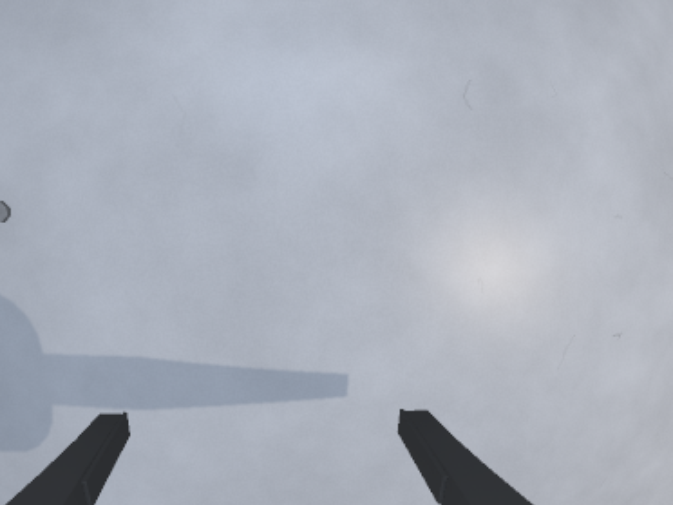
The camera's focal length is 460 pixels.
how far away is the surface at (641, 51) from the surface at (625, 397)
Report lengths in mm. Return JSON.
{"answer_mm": 156}
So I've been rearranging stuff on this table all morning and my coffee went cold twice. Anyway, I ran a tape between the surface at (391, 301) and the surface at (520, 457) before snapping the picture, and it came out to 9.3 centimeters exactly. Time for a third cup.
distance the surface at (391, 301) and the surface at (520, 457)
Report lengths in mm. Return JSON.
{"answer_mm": 93}
